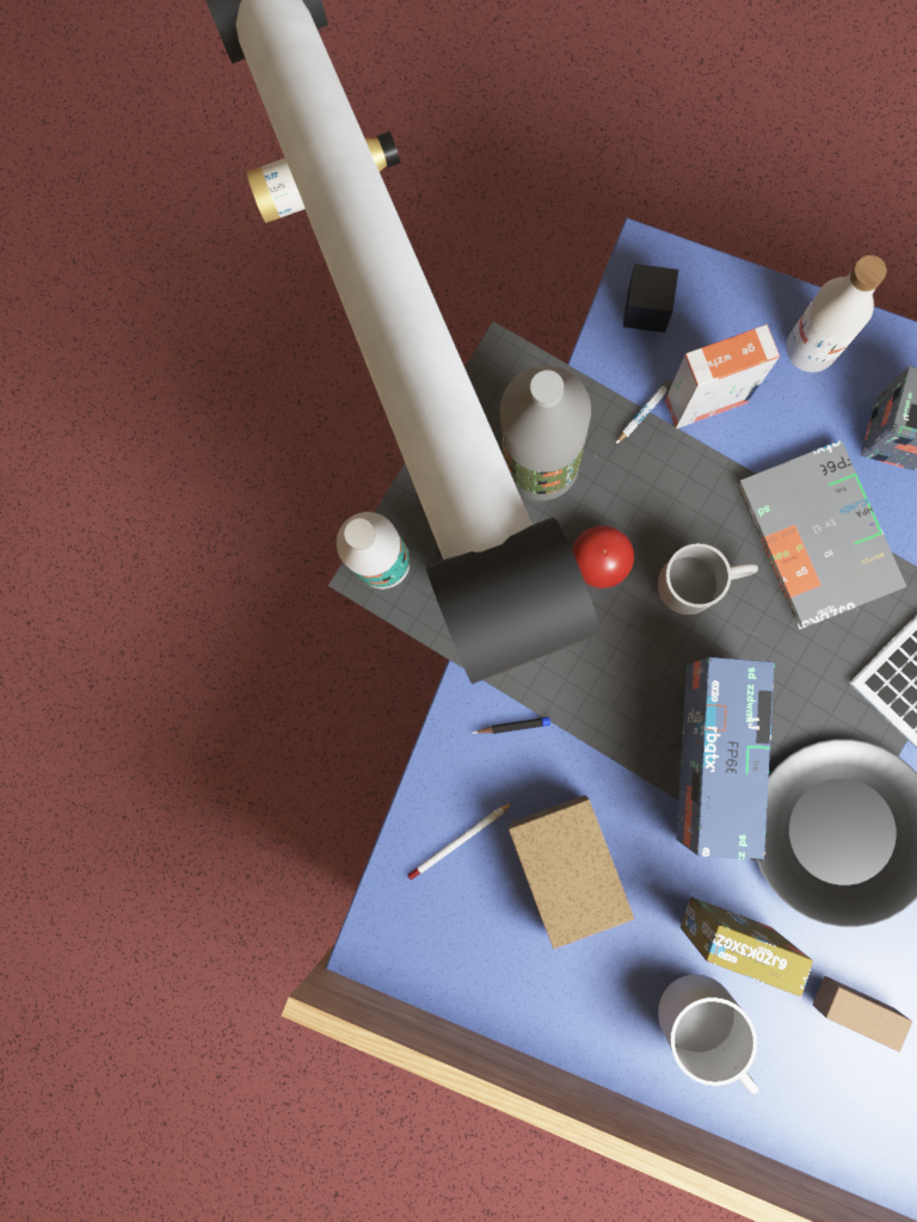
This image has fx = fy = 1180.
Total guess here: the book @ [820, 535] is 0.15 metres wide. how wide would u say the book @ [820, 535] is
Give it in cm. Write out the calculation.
Distance from the camera: about 132.1 cm
Edges: (769, 556), (873, 511)
Size in pixels = sqrt((873 - 769)^2 + (556 - 511)^2) = 113 px
Real size = distance from the camera * size in pixels / focal length = 132.1 * 113 / 1180 = 12.7 cm
